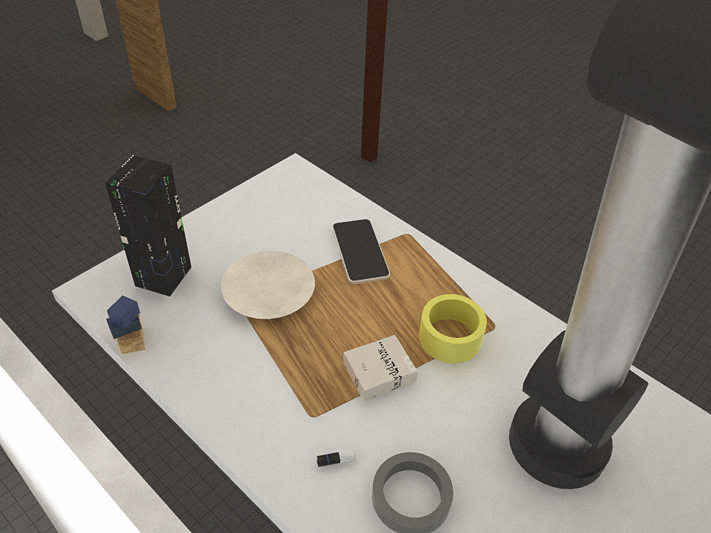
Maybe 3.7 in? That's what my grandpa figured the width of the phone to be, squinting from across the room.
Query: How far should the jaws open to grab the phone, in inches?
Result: Approximately 2.9 in.
